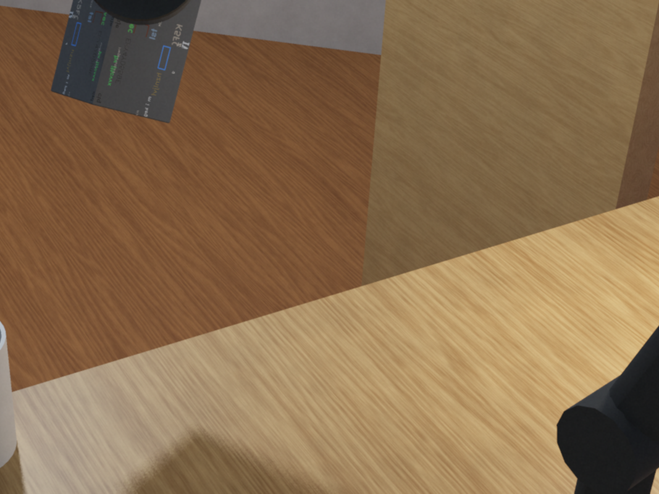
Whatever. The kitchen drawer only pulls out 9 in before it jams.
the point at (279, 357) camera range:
42 in.
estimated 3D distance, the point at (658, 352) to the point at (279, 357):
18 in.
